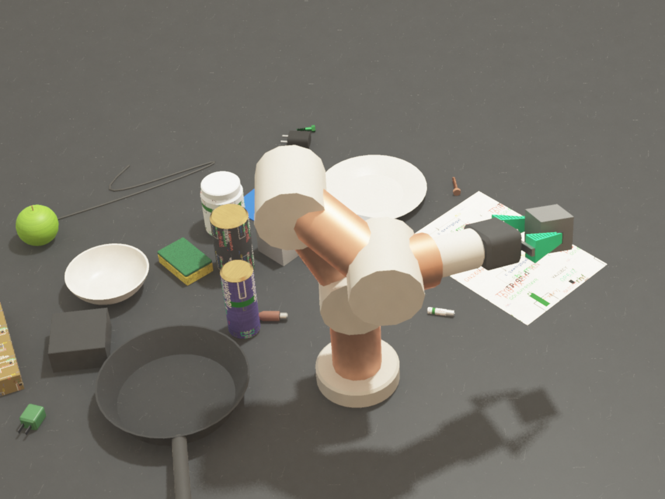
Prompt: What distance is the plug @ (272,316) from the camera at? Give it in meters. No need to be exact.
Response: about 2 m

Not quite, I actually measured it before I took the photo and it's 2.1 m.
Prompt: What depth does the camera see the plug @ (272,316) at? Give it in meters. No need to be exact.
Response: 2.1 m

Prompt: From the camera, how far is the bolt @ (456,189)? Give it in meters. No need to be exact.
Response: about 2.3 m

